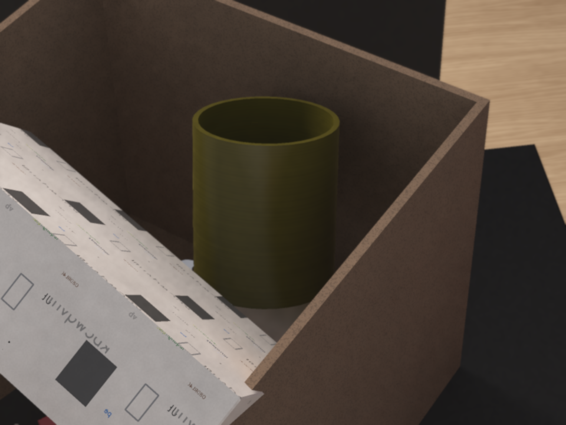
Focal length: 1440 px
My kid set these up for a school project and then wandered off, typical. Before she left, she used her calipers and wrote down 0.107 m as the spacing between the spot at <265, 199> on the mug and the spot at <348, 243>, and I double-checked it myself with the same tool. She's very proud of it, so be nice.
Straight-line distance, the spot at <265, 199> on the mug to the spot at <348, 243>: 0.107 m.
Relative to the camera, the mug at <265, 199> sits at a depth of 0.534 m.
